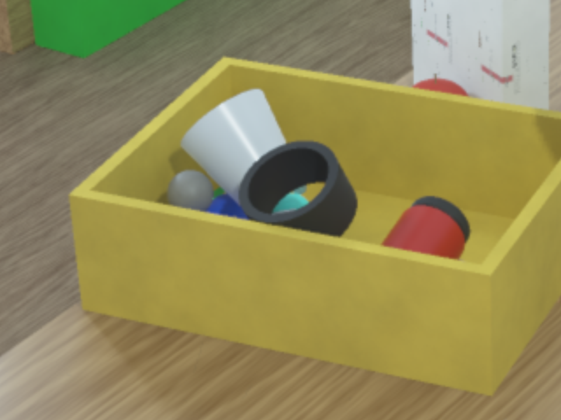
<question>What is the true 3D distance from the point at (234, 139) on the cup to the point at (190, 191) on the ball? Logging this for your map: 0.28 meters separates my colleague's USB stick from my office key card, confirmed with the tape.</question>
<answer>roughly 0.06 meters</answer>
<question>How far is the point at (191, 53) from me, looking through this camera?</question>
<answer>roughly 4.28 meters</answer>
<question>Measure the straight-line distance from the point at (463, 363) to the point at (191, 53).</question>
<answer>roughly 2.45 meters</answer>
